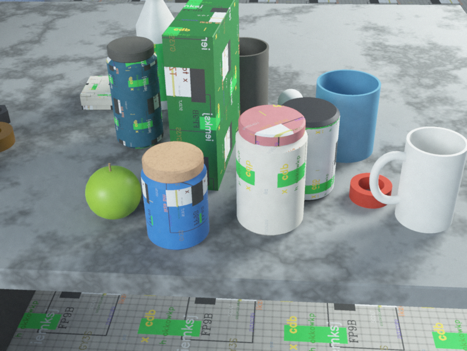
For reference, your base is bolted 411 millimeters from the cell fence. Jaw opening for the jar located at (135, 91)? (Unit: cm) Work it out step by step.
Distance ≈ 84.2 cm
Opposite edges: (111, 95), (159, 89)
Size in the image = √((159 − 111)² + (95 − 89)²) = 48 px
Focal length ≈ 620 px
Physical size = distance × size in the image ÷ focal length = 84.2 × 48 ÷ 620 = 6.5 cm
